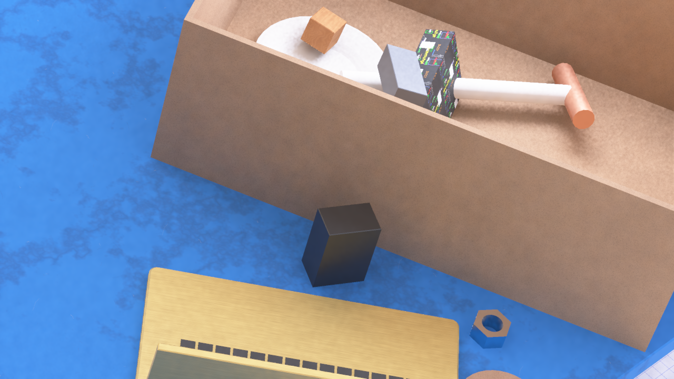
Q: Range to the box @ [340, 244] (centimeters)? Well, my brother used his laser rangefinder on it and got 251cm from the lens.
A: 251cm
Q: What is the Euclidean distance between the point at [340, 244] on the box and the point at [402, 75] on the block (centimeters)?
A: 20cm
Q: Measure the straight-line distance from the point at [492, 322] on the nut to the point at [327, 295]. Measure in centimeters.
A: 16cm
